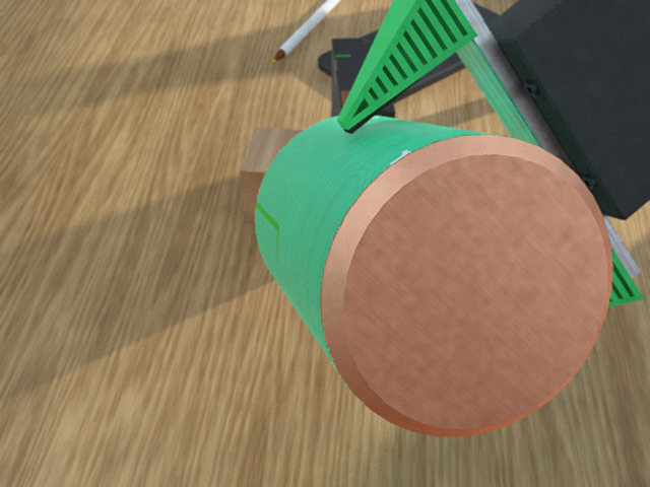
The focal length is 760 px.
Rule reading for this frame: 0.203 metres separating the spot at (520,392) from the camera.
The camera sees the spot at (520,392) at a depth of 0.203 metres.
